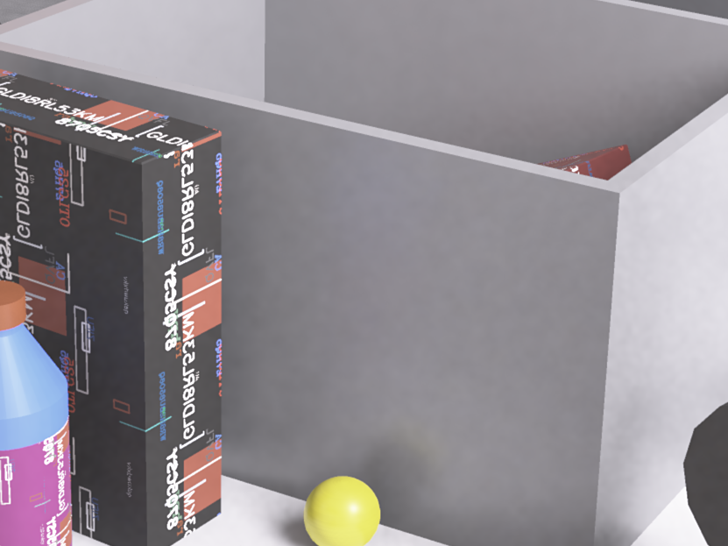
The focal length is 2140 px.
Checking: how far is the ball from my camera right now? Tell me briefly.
About 110 cm from the camera.
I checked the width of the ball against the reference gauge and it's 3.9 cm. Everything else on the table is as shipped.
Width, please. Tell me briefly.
3.9 cm wide.
